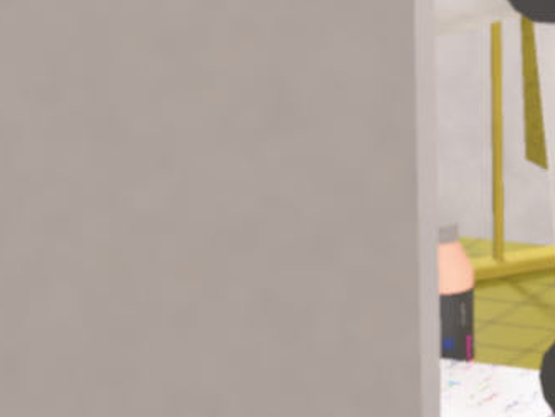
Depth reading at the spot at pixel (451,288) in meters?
2.3m
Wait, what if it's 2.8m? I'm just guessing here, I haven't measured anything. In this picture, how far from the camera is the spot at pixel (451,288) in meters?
2.3m
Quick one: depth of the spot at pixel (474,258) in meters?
2.6m
